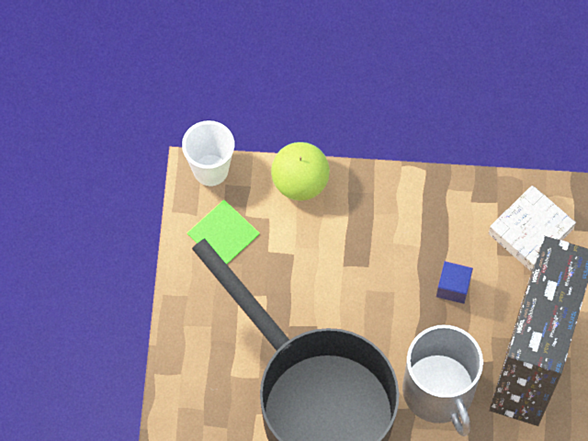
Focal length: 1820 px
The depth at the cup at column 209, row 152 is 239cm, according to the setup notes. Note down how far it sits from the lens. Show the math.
Distance from the camera ≈ 239.0 cm (your figure)
So the depth is 239.0 cm.
